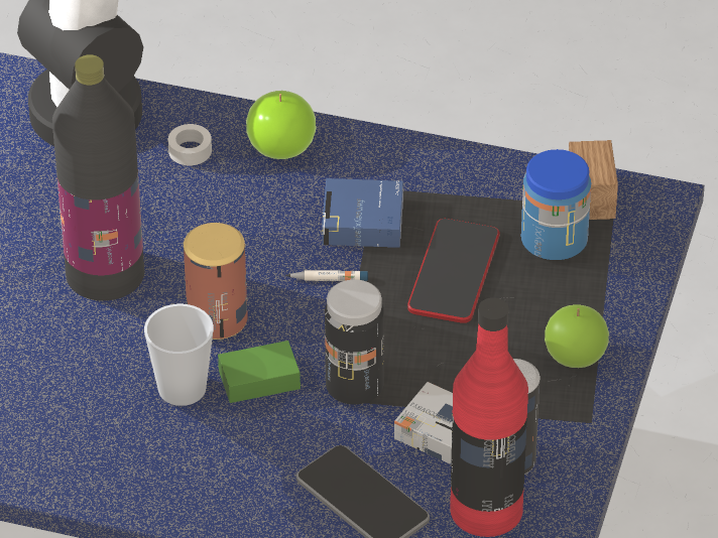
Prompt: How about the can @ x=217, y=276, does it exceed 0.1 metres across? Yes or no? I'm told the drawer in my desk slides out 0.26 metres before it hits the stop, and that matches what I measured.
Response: No

